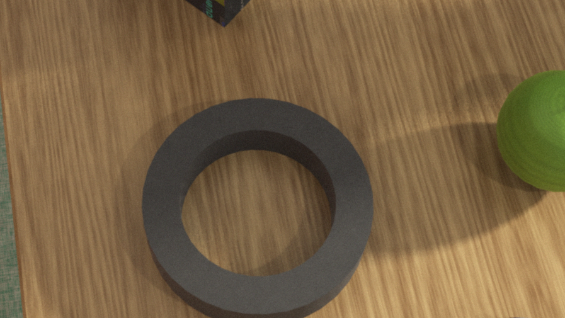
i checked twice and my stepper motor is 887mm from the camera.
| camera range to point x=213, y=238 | 499mm |
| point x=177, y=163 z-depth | 489mm |
